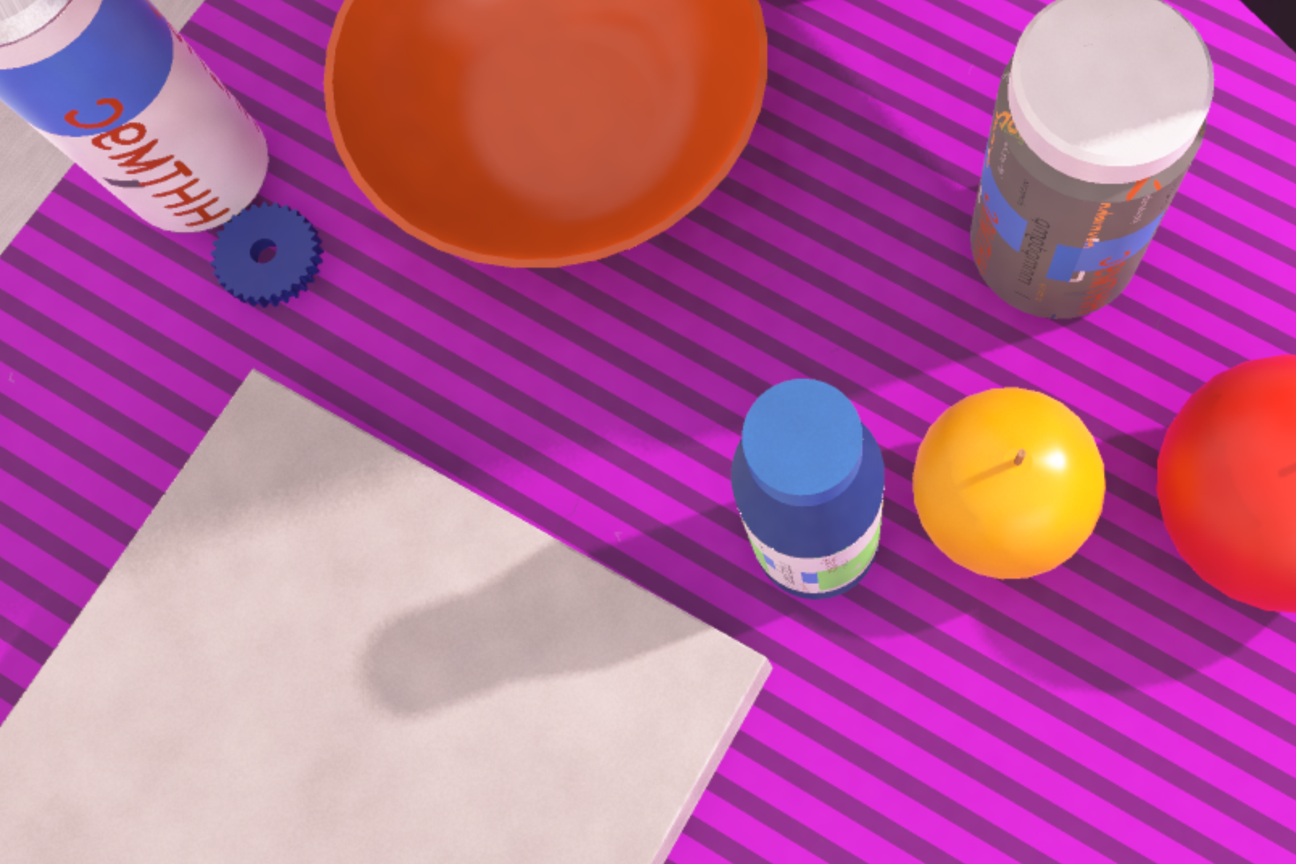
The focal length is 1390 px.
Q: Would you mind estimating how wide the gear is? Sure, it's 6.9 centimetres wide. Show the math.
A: Actual size ~ 6.9 cm (from the question)
So the width is 6.9 cm.
